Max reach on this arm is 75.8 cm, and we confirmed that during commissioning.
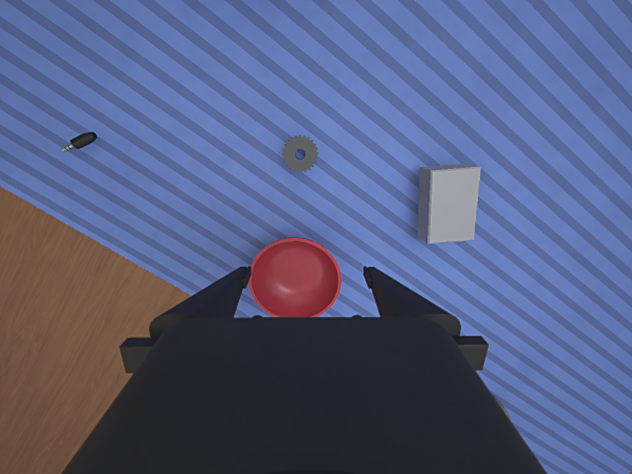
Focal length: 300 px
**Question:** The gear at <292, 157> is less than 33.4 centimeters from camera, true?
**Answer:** Yes.

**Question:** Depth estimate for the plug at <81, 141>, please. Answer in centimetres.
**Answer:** 26.5 centimeters.

